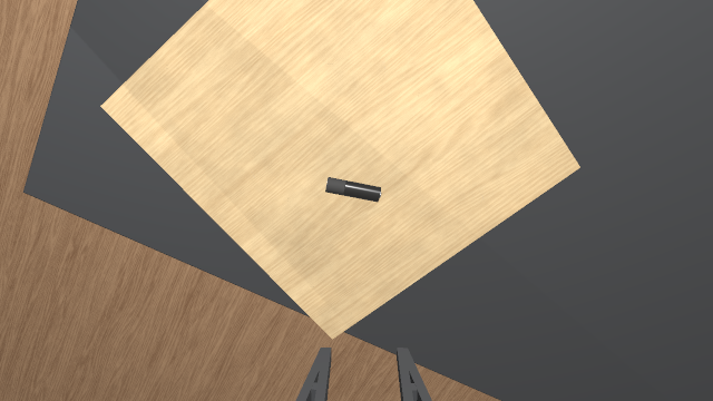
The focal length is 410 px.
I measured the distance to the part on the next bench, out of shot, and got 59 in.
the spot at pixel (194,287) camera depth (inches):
58
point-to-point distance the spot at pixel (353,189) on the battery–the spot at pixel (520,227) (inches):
6.7
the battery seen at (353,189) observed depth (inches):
14.5
